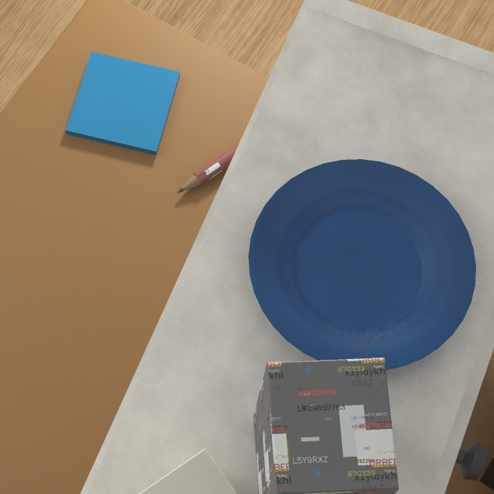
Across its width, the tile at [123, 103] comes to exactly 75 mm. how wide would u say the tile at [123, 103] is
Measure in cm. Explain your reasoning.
Physical size = 7.5 cm (as stated)
There's nothing to calculate: the width is 7.5 cm.
